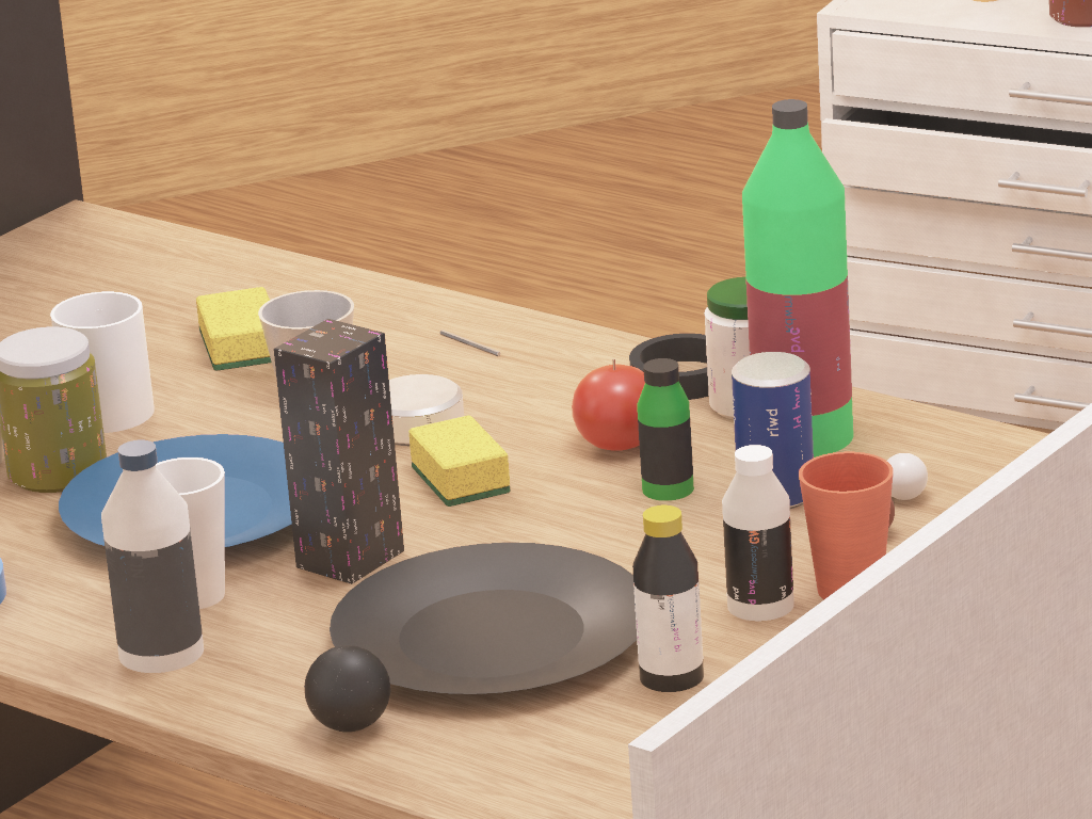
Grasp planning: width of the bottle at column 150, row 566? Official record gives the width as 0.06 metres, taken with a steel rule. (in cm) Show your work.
Actual size ≈ 6.0 cm (from the question)
Answer: 6.0 cm
